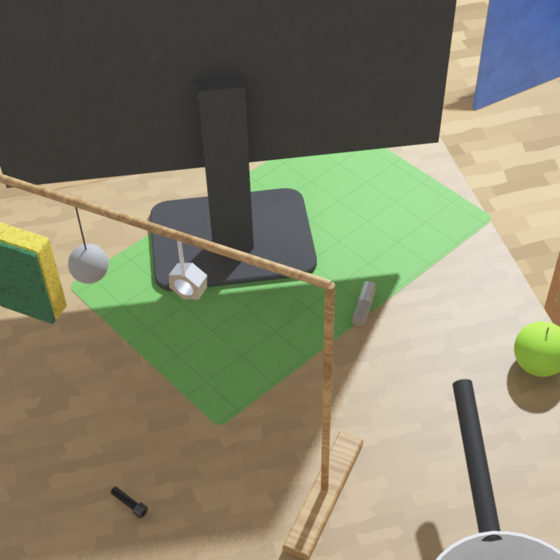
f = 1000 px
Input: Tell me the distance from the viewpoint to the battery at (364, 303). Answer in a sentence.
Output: It's 128.1 centimeters away.
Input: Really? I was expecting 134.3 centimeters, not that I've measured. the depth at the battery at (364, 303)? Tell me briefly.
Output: Estimated at 128.1 centimeters.
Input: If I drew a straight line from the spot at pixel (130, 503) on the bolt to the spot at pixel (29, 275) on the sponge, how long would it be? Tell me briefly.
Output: Close to 28.3 centimeters.
